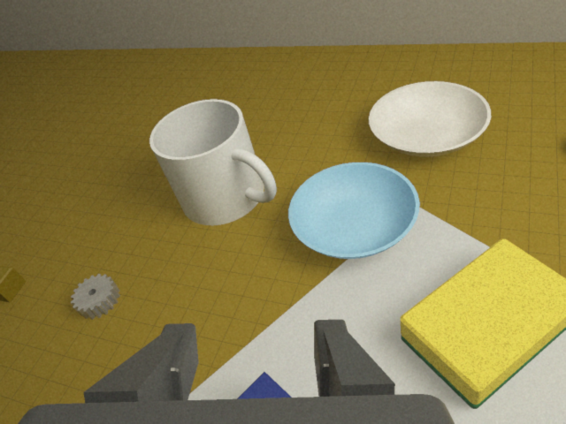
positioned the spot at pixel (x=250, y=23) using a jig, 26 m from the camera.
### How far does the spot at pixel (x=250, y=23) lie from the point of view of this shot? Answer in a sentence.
It looks closer to 25.8 inches, so I'd double-check that 26 m.

